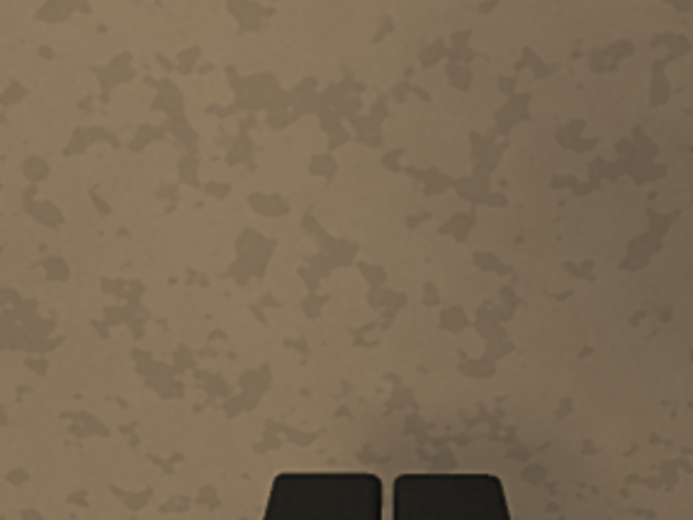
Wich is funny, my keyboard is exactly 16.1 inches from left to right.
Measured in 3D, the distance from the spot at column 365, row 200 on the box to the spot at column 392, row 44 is 0.6 inches.
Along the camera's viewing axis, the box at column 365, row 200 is 5.2 inches out.
